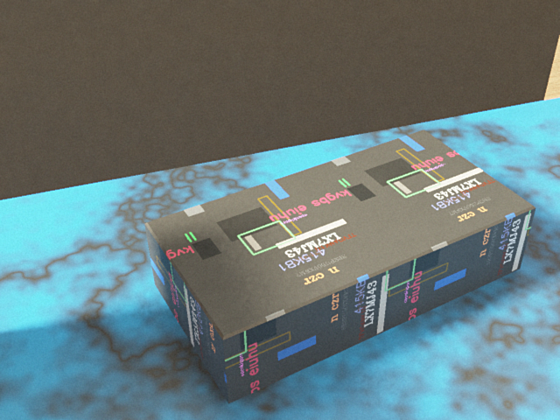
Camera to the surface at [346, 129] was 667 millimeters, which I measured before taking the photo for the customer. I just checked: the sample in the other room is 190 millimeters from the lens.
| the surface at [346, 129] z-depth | 667 millimeters |
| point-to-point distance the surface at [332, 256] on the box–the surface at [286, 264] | 17 millimeters |
